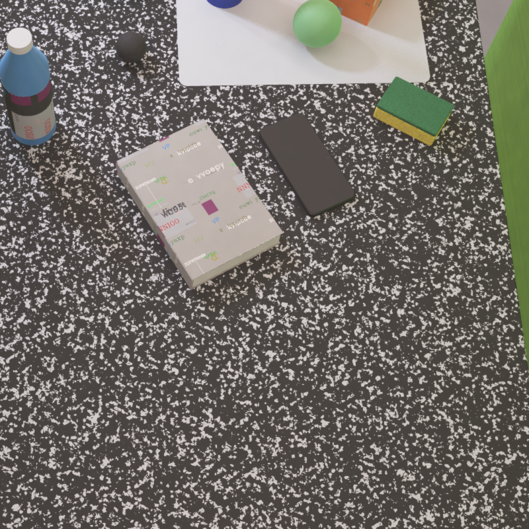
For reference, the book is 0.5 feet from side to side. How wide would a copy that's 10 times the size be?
5 feet
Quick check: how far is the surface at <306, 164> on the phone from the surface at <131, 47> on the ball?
1 foot
